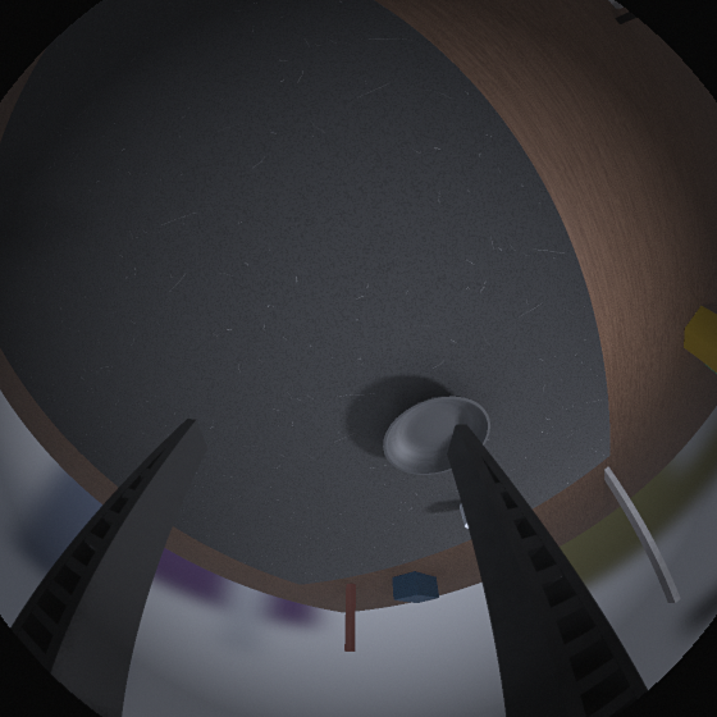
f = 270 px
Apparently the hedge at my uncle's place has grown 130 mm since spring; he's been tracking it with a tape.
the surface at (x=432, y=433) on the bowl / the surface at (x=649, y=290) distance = 1795 mm
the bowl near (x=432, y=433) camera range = 297 mm
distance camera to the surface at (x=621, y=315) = 998 mm
